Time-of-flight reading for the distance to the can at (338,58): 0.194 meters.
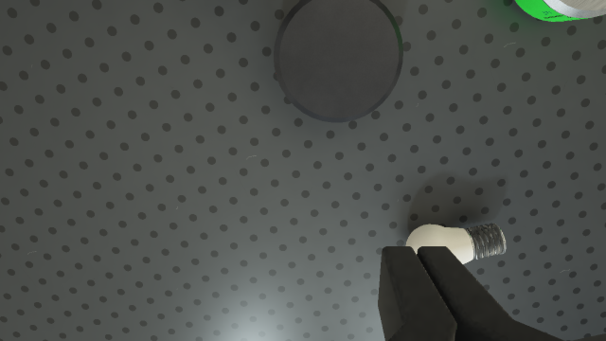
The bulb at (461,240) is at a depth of 0.233 meters.
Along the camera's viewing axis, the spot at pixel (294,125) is 0.235 meters out.
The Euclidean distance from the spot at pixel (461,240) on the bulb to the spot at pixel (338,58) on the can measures 0.14 meters.
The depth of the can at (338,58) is 0.194 meters.
